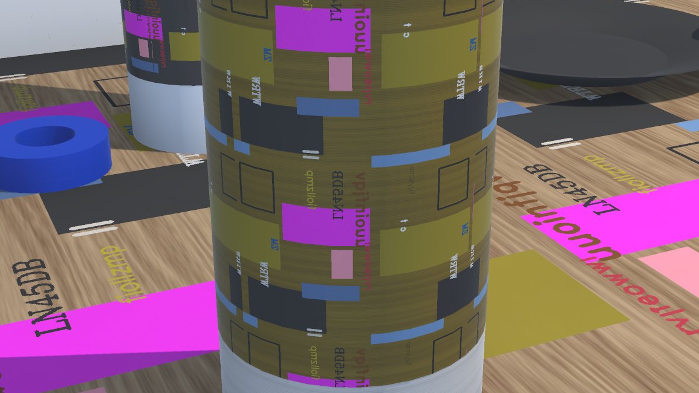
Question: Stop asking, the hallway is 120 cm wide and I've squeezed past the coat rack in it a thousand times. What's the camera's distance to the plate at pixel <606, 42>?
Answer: ~78.7 cm

